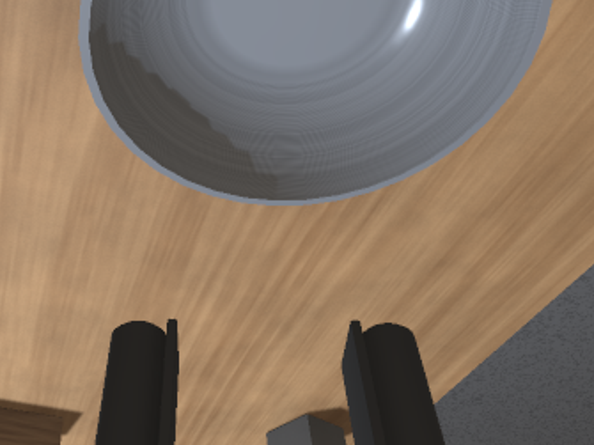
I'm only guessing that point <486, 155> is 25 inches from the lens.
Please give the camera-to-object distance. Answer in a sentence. Relative to the camera, point <486, 155> sits at a depth of 11.8 inches.
